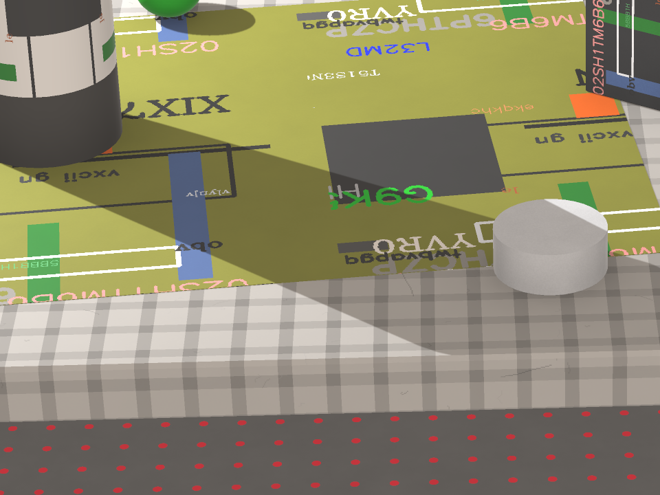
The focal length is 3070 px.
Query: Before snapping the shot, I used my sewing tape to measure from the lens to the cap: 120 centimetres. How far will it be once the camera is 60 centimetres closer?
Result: 60 centimetres.
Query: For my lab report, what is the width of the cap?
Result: 4 centimetres.
